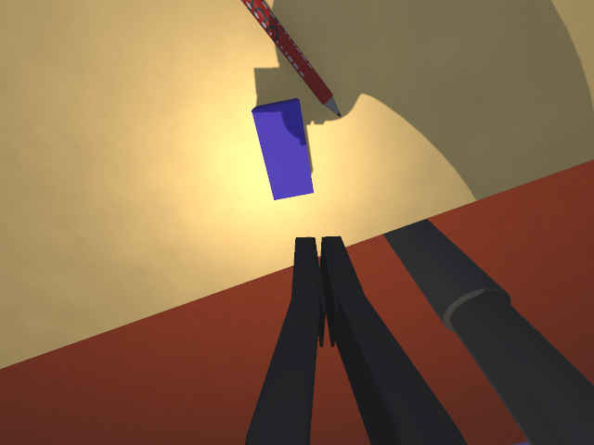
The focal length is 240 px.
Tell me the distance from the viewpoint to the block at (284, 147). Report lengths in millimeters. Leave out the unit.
187
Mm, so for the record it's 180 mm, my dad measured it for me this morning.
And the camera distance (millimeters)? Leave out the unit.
180
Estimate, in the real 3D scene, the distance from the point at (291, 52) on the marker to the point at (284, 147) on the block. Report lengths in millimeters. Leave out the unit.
65
